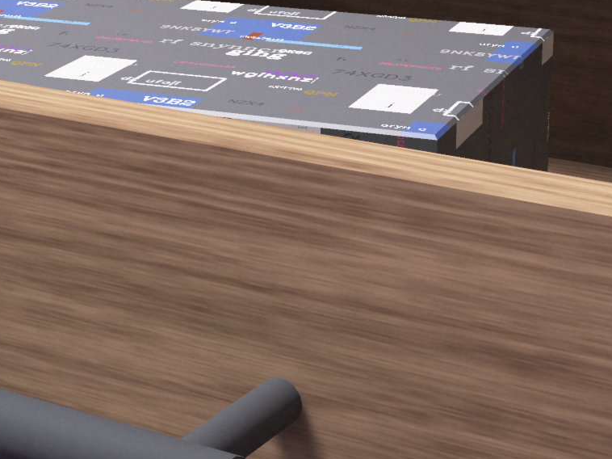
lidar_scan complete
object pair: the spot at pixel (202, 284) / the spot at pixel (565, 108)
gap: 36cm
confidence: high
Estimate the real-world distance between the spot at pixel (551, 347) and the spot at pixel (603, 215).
Roughly 3cm.
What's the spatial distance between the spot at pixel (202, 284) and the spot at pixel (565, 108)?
36cm.
